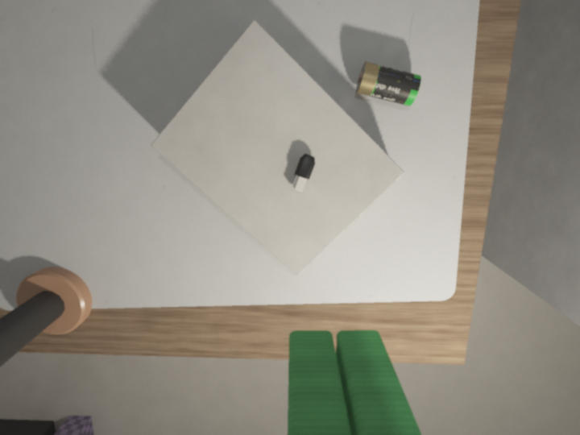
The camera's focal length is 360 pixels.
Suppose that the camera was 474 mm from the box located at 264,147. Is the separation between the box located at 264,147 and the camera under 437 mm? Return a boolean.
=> false
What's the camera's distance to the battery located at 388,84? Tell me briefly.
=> 475 mm from the camera.
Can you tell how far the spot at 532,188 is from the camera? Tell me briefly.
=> 944 mm from the camera.
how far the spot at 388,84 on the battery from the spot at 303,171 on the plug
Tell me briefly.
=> I get 163 mm.
